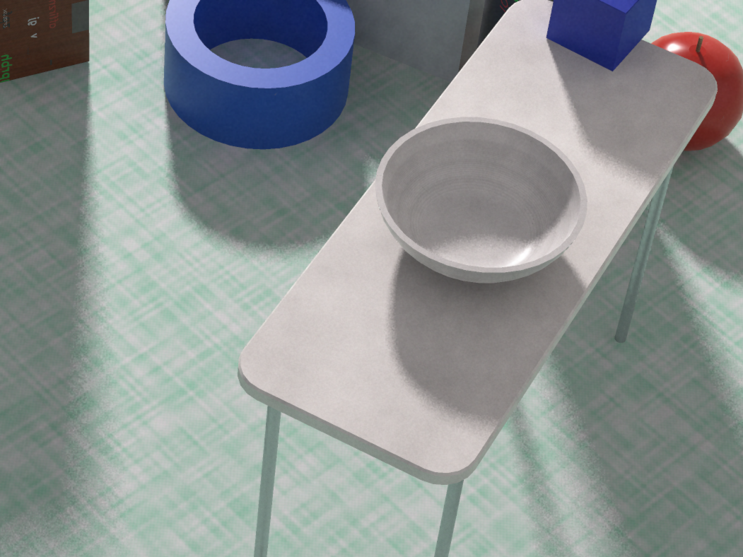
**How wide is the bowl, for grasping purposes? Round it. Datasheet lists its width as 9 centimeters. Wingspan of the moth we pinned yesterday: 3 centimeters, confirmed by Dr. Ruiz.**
9 centimeters

